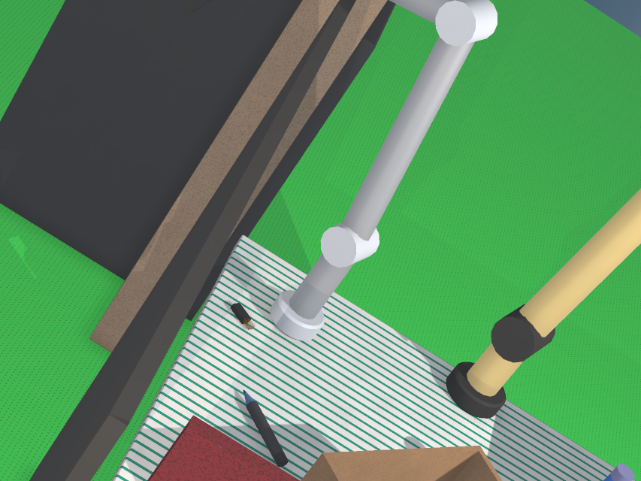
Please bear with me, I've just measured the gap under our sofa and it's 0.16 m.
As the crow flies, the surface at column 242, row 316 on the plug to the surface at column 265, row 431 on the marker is 0.25 m.
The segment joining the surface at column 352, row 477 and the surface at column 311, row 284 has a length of 0.44 m.
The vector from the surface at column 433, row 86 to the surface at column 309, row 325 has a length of 0.45 m.
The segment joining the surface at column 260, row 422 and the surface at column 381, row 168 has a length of 0.42 m.
